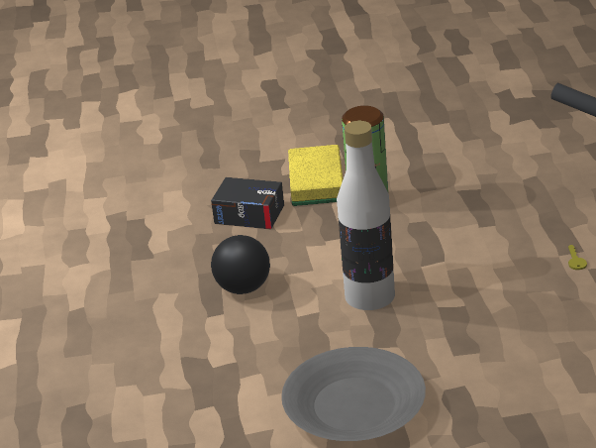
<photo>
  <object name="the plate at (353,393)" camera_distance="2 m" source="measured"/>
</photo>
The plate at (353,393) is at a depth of 2 m.
